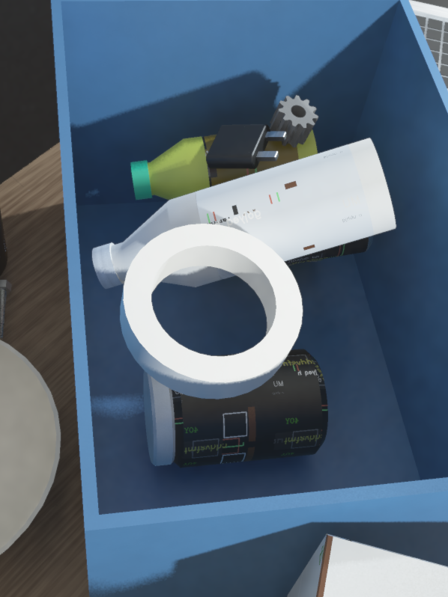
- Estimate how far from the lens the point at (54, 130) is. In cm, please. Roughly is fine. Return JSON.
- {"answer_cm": 118}
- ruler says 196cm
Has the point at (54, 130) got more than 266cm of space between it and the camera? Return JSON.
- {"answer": false}
